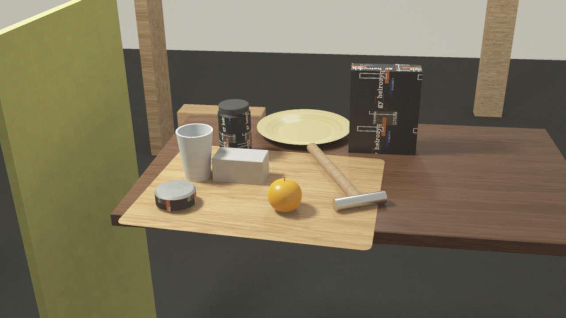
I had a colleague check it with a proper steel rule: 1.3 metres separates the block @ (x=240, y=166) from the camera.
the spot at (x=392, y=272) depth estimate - 2.55 metres
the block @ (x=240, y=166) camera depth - 1.3 metres
